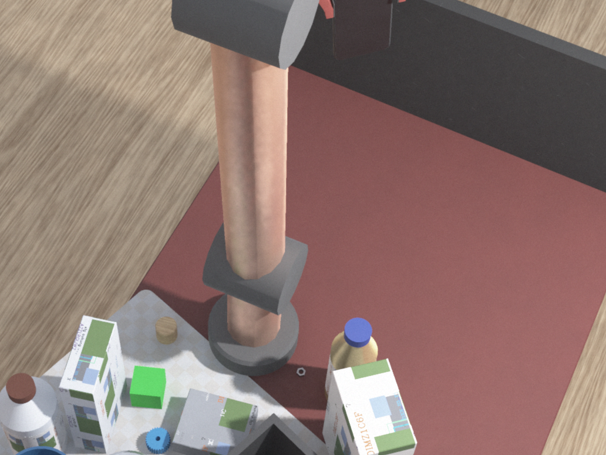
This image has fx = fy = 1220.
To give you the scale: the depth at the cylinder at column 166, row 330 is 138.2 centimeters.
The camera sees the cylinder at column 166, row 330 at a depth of 138.2 centimeters.
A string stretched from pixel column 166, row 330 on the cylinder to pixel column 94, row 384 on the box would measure 19.2 centimeters.
